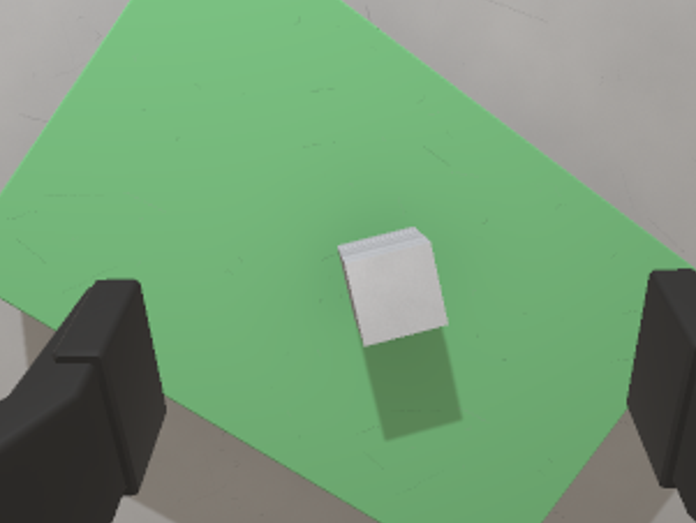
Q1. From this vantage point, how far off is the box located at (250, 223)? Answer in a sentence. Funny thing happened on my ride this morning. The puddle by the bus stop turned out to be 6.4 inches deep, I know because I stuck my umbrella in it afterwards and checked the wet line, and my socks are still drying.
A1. The depth of the box located at (250, 223) is 9.8 inches.

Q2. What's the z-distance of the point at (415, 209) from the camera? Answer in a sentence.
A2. Along the camera's viewing axis, the point at (415, 209) is 10 inches out.

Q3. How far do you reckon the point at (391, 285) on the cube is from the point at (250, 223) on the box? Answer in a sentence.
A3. Between the point at (391, 285) on the cube and the point at (250, 223) on the box, the distance is 2.1 inches.

